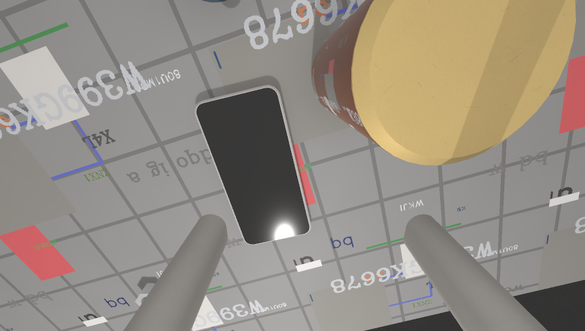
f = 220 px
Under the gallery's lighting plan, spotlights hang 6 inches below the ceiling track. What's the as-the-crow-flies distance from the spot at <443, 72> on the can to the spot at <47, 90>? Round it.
10 inches
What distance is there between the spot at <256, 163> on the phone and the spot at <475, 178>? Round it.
8 inches
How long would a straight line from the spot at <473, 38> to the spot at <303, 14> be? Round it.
5 inches
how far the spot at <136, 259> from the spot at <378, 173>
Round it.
11 inches
